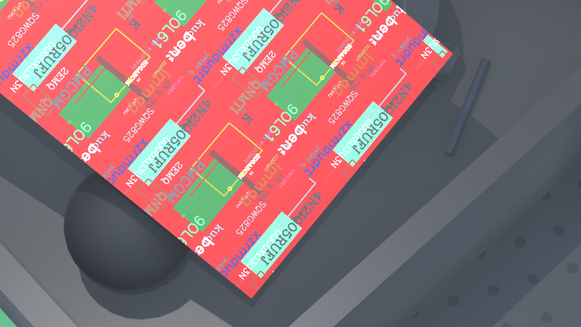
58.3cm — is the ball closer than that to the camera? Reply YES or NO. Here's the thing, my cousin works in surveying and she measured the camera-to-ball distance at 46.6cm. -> YES
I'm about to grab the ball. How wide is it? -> 3.7cm
